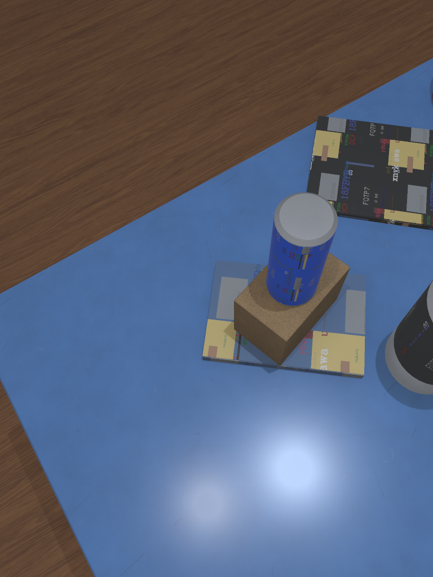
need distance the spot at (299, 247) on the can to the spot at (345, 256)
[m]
Looks like 0.269 meters.
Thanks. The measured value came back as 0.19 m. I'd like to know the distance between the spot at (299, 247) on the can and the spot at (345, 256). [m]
No need to estimate: it's 0.19 meters.
